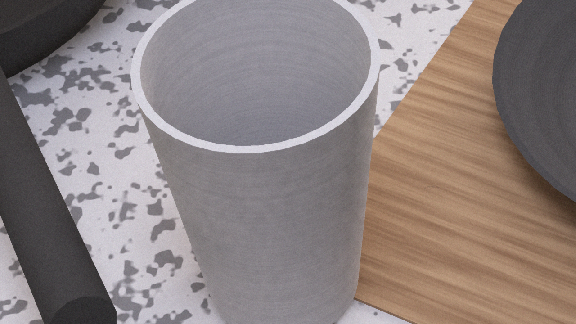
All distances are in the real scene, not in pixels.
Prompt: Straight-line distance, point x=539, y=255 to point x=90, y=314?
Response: Approximately 17.6 cm.

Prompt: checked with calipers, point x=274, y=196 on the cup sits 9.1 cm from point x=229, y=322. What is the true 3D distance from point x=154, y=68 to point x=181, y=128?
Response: 3.1 cm

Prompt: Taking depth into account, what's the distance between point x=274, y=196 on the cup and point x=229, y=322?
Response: Straight line: 9.1 cm.

